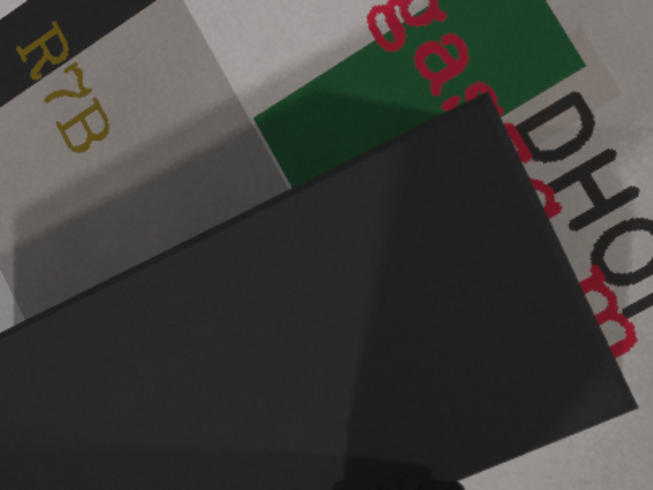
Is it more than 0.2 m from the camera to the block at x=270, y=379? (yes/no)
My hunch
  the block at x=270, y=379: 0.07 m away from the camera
No
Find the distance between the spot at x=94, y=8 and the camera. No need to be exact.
0.18 m
